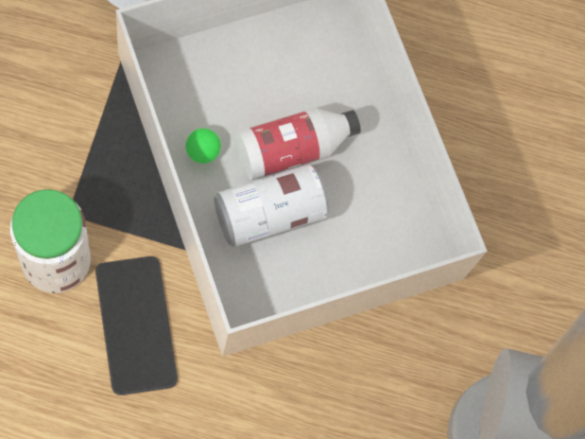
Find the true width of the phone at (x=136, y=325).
0.08 meters.
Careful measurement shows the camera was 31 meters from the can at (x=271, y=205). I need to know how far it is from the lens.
31 meters can't be right. It looks like about 1.56 meters.
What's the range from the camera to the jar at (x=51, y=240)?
1.45 meters.
